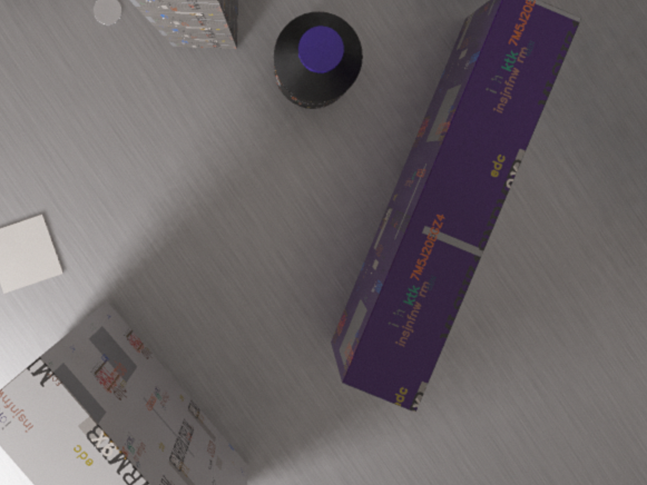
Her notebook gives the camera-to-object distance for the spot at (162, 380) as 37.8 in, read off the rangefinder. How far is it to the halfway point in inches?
18.9
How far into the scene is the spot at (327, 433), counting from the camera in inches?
39.9
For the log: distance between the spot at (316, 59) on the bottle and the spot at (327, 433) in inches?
13.9
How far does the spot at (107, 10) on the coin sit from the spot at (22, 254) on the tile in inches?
8.3
